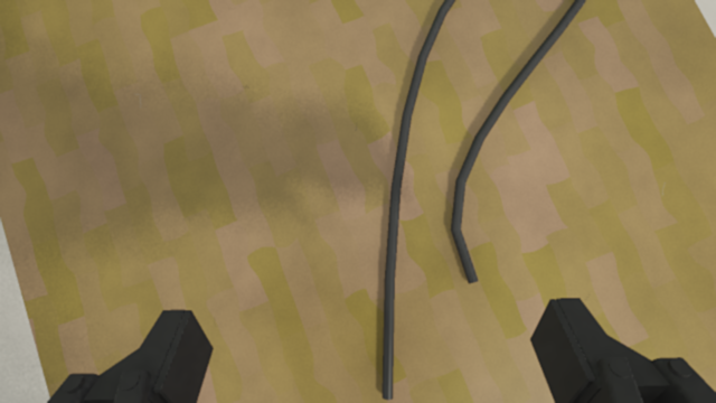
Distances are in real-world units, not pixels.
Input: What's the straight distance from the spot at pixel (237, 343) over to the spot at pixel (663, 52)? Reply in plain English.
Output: 0.272 m or so.
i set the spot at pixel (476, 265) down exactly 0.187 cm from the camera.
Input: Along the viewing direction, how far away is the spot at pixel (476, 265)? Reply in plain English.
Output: Roughly 0.187 m. The 0.187 cm figure must have the wrong number or unit.
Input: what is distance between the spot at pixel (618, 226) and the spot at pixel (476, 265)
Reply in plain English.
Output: It's about 0.076 m.
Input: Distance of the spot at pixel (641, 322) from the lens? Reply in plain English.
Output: About 0.182 m.
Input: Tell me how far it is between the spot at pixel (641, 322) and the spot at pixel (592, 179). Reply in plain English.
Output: Estimated: 0.074 m.
